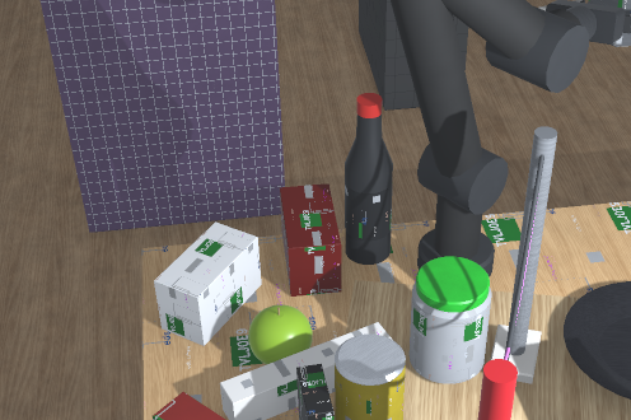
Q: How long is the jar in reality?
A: ~0.143 m
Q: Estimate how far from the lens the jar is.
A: ~1.138 m
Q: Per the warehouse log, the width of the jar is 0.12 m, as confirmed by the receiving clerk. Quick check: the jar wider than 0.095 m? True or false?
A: True
